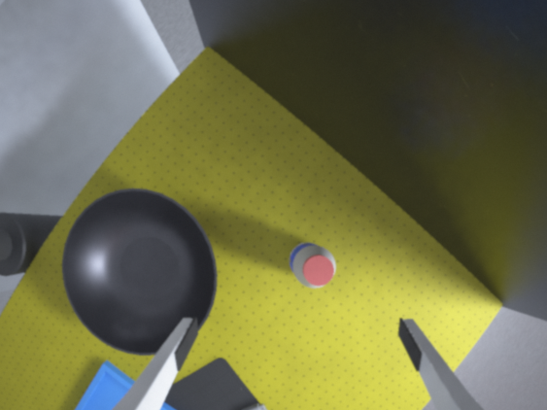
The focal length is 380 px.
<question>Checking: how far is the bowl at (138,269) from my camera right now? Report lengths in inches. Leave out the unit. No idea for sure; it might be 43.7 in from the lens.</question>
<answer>18</answer>
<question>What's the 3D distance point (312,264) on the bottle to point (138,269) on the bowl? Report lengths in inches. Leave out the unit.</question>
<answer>9.2</answer>
